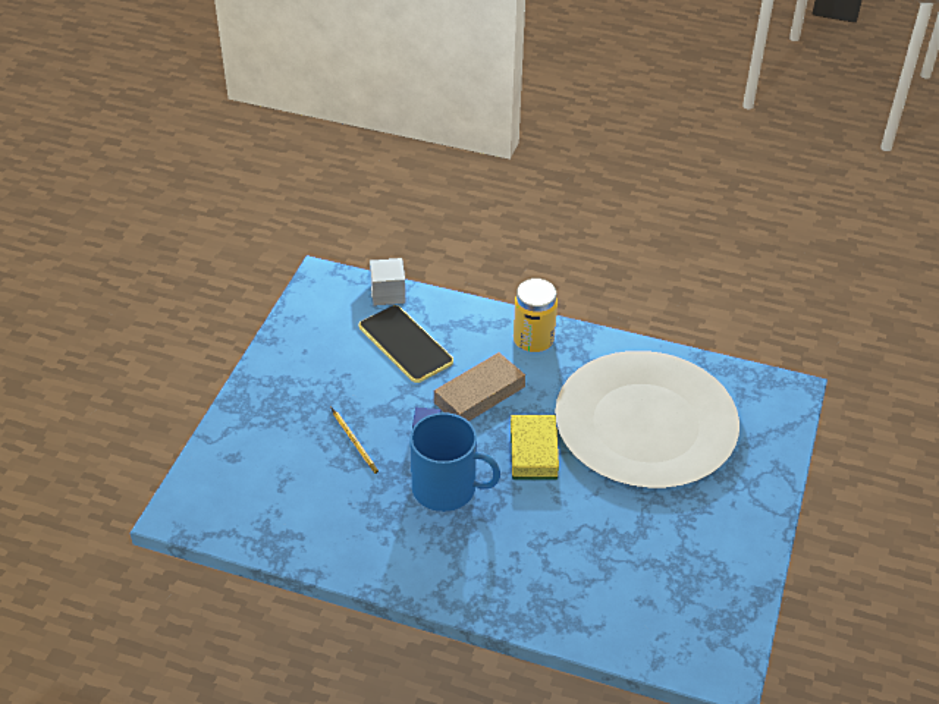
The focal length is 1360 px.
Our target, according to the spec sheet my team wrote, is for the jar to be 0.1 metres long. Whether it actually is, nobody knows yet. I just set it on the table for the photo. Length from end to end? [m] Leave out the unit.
0.11

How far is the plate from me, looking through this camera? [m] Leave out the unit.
1.99

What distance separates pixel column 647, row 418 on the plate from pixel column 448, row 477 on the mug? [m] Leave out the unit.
0.34

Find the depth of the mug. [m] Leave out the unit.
1.82

